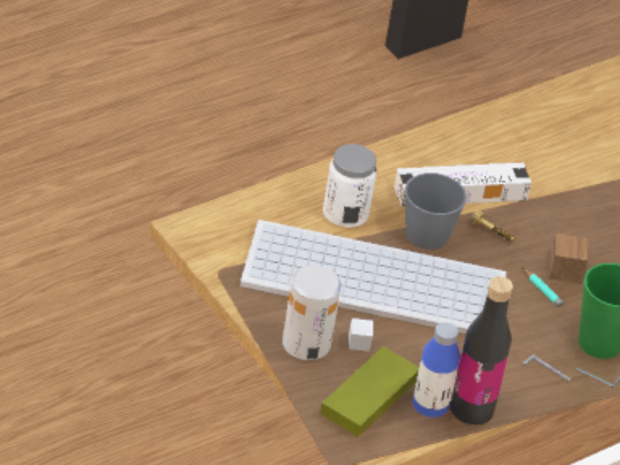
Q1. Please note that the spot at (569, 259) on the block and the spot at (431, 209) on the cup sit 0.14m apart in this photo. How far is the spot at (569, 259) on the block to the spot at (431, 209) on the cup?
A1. 0.14m

